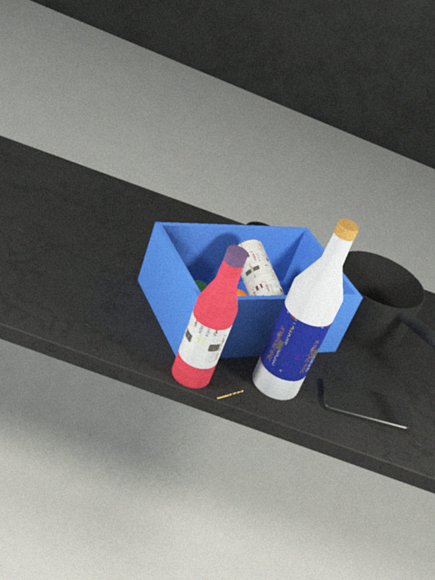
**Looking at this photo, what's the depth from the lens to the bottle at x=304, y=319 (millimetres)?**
1133 millimetres.

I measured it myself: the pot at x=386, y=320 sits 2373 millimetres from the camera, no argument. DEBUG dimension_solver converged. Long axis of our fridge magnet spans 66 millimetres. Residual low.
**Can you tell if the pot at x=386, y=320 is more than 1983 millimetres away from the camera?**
Yes.

